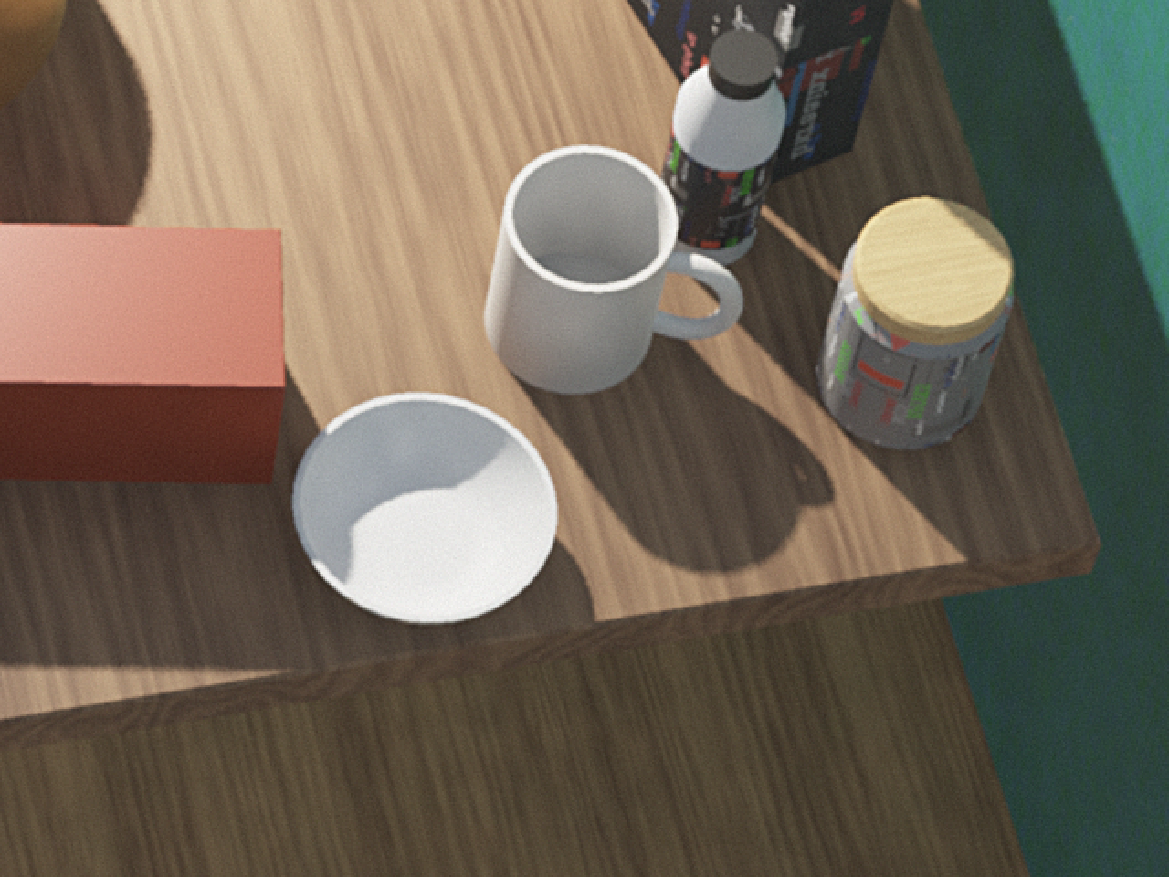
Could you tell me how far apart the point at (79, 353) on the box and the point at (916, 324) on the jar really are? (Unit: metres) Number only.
0.37
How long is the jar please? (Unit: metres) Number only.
0.12
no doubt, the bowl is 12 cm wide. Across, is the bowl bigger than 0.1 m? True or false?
true
